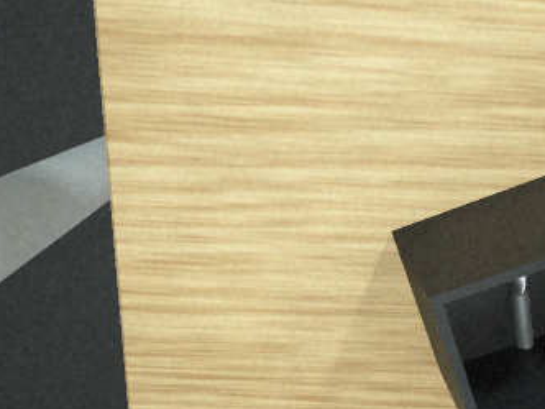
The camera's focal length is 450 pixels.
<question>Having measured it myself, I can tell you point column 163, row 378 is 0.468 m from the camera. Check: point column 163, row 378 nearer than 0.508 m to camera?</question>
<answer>yes</answer>
